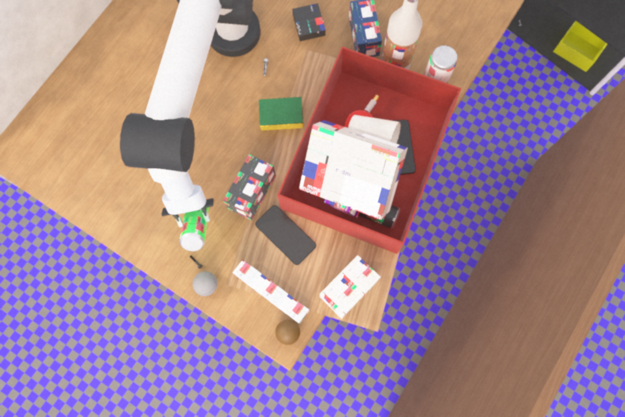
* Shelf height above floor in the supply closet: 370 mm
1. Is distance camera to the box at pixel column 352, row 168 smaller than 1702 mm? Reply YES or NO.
YES
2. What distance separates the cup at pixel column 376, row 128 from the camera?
1292 mm
